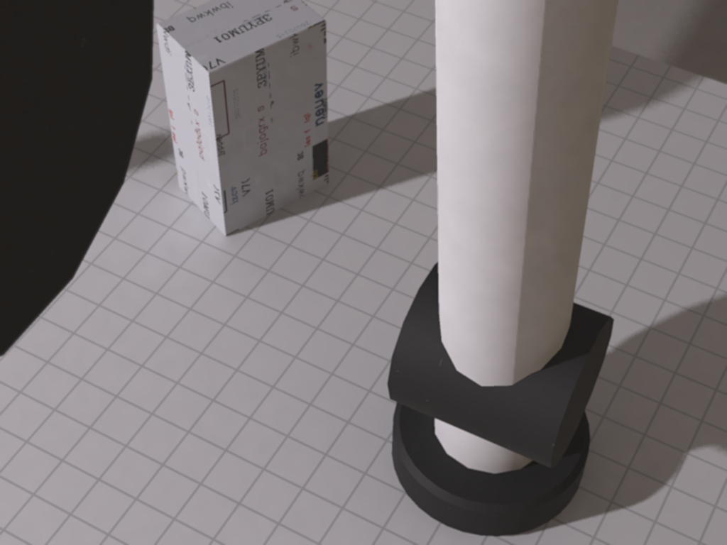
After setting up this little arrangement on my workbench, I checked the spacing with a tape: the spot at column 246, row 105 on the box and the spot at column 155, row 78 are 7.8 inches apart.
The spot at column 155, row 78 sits 37.5 inches from the camera.
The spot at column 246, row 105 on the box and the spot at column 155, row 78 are 7.8 inches apart.
